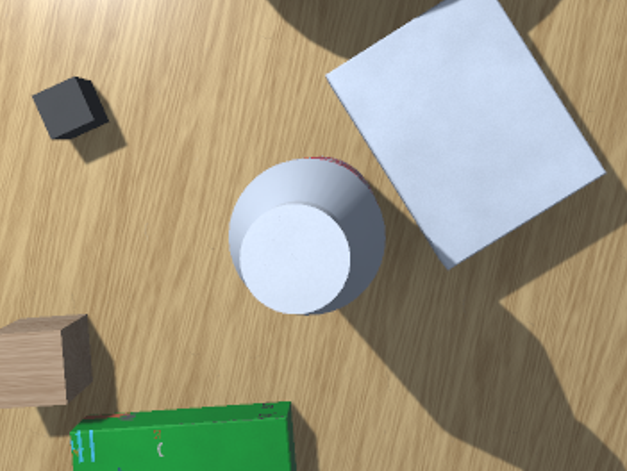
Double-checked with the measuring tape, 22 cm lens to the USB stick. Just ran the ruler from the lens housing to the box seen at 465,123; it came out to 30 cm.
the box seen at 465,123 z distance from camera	30 cm.
